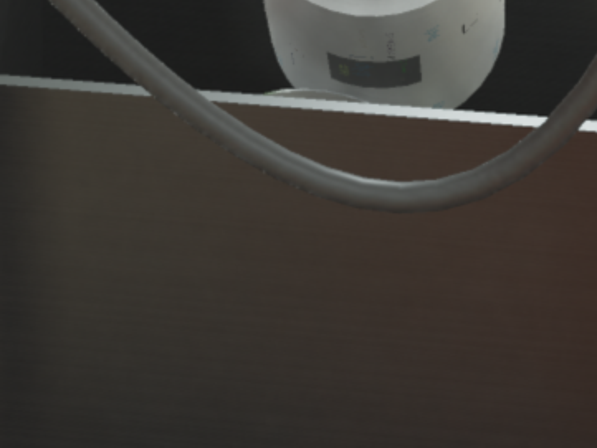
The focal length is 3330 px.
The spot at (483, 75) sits 105 centimetres from the camera.
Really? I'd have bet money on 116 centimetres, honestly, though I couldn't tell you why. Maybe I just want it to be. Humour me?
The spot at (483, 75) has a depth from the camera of 105 centimetres.
